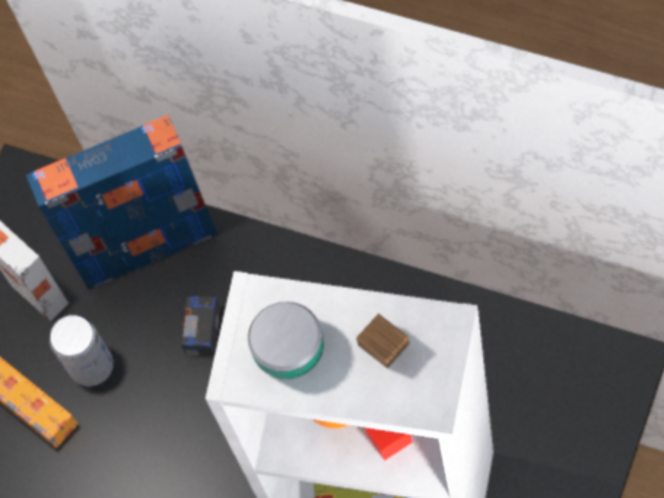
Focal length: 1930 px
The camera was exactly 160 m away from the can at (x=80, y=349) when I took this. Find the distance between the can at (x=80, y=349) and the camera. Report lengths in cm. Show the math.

160 m can't be right, so I'll go by the picture.
True size ≈ 6.3 cm
Endpoints: (61, 363), (99, 338)
Size in pixels = √((99 - 61)² + (363 - 338)²) = 45 px
Depth = focal length × true size / size in pixels = 1930 × 6.3 / 45 = 270.2 cm
